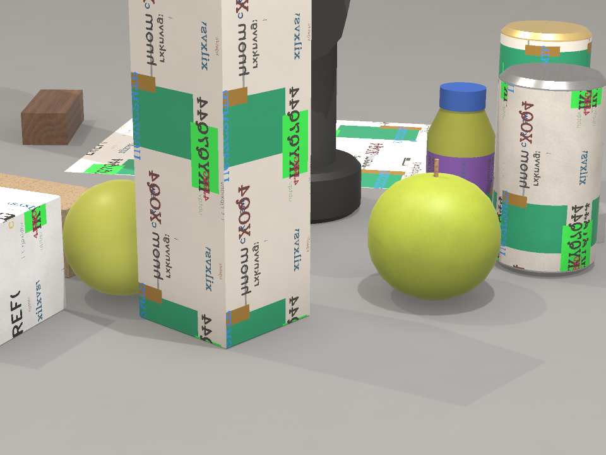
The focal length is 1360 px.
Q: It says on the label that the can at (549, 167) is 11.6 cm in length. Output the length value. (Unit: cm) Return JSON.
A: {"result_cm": 11.6}
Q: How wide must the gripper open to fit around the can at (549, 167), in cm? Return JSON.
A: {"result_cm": 5.7}
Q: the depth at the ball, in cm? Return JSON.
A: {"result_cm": 66}
